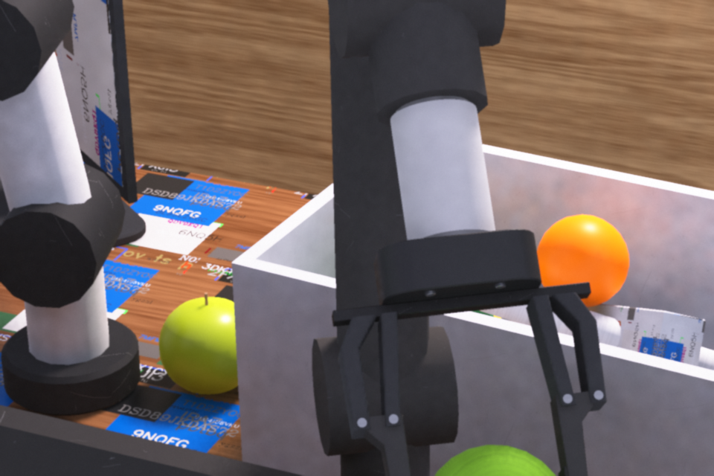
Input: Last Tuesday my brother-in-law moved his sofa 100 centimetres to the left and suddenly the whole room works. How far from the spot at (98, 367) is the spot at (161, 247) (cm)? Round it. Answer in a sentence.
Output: The segment joining the spot at (161, 247) and the spot at (98, 367) has a length of 27 centimetres.
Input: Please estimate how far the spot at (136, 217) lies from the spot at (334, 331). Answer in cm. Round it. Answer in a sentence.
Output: A string stretched from the spot at (136, 217) to the spot at (334, 331) would measure 49 centimetres.
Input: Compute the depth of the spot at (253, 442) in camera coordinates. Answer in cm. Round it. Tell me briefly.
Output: The spot at (253, 442) sits 155 centimetres from the camera.
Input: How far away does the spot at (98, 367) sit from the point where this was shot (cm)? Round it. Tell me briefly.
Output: The spot at (98, 367) is at a depth of 163 centimetres.
